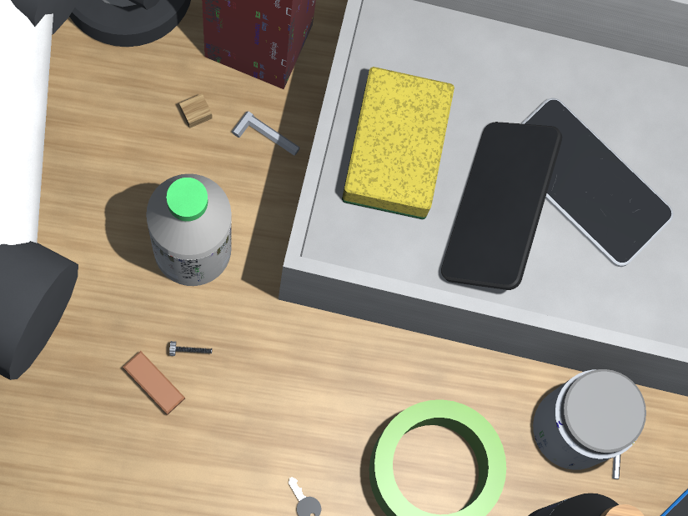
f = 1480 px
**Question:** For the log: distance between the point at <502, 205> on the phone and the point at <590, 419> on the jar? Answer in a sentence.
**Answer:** Measured in 3D, the distance from the point at <502, 205> on the phone to the point at <590, 419> on the jar is 211 millimetres.

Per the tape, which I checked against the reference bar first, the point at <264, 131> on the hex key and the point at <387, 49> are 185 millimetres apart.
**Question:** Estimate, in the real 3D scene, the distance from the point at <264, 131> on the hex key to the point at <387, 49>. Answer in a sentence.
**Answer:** Going straight from the point at <264, 131> on the hex key to the point at <387, 49> covers 185 millimetres.

